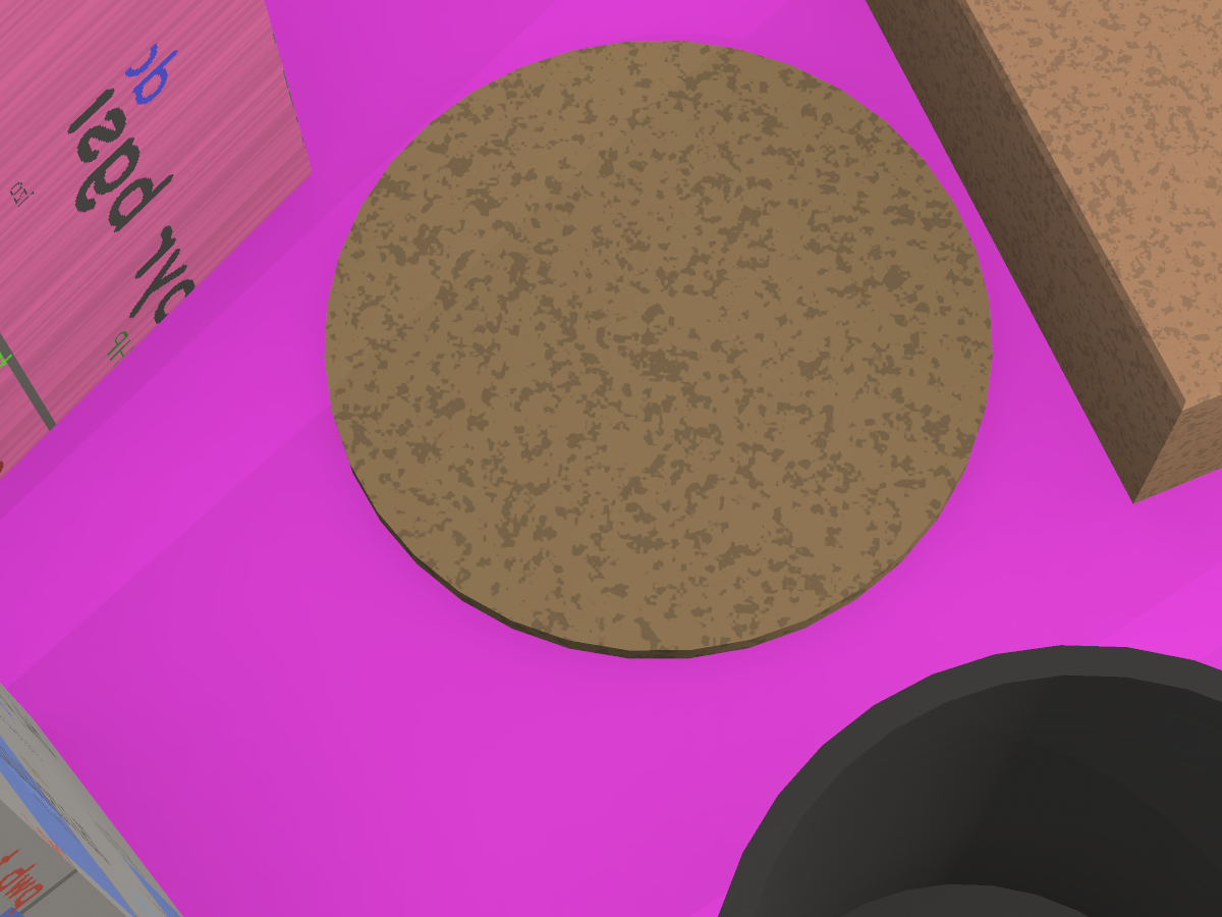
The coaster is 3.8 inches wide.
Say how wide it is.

3.8 inches

